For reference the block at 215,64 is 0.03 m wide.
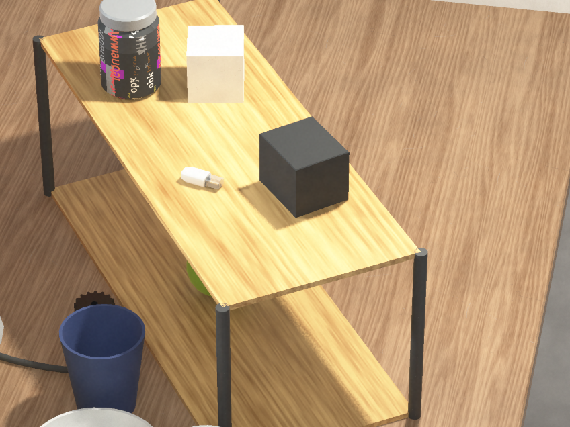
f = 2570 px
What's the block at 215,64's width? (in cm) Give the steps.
Physical span = 3.0 cm (from the question)
Answer: 3.0 cm
